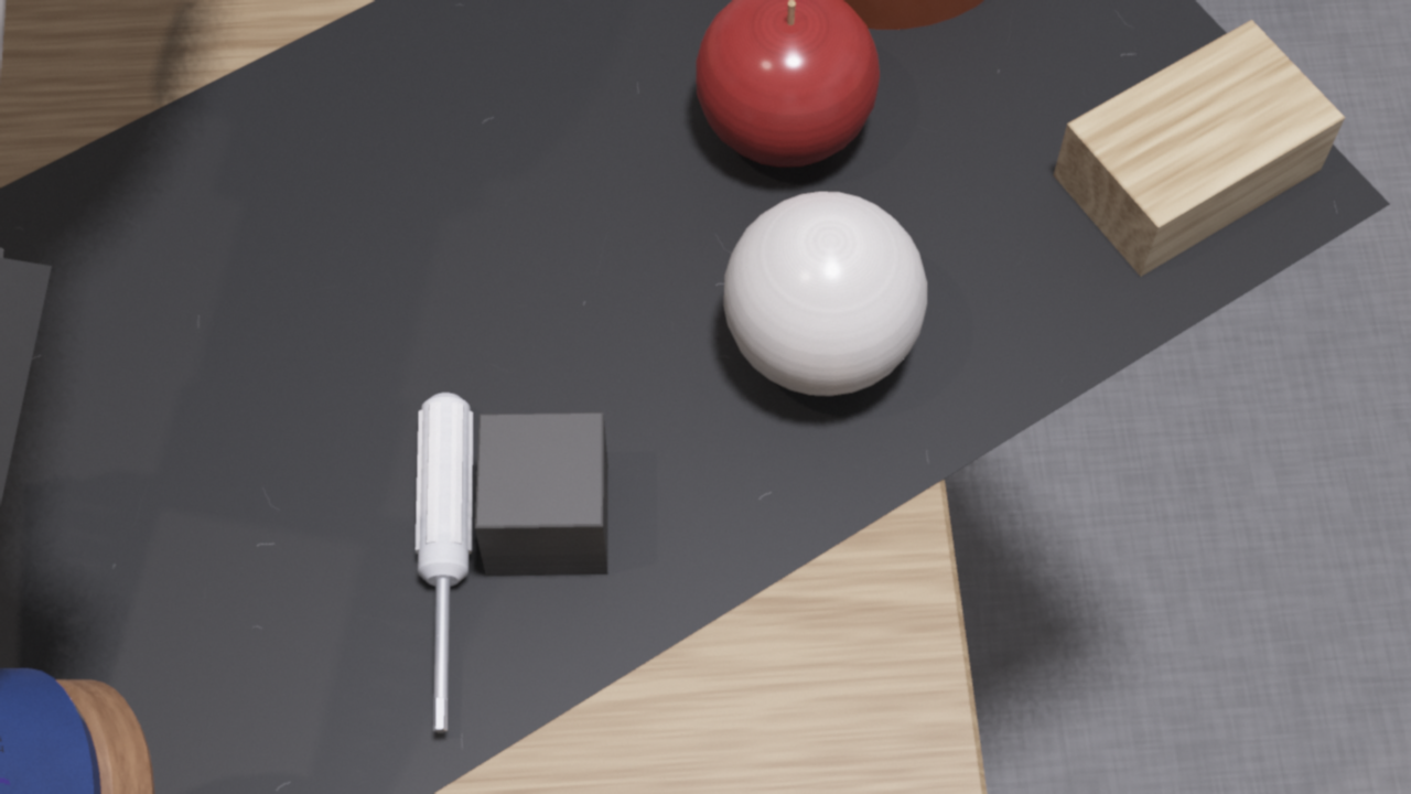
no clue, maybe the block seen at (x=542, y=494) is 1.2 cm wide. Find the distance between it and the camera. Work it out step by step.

Real size ≈ 4.1 cm
Endpoints: (476, 494), (607, 494)
Size in the image = 607 − 476 = 131 px
Focal length ≈ 2100 px
Distance from the camera = focal length × real size ÷ size in the image = 2100 × 4.1 ÷ 131 = 65.7 cm
